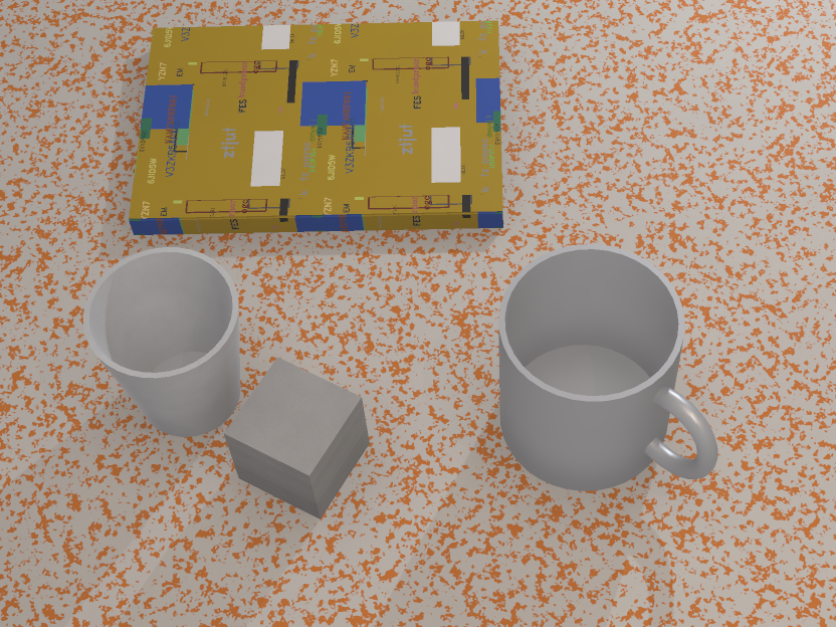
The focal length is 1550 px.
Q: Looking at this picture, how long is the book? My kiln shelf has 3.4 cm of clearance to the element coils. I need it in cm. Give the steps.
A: Distance from the camera ≈ 89.8 cm
Edge pixels: (140, 131), (500, 124)
Size in the image = sqrt((500 - 140)^2 + (131 - 124)^2) = 360 px
Actual size = distance from the camera * size in the image / focal length = 89.8 * 360 / 1550 = 20.9 cm
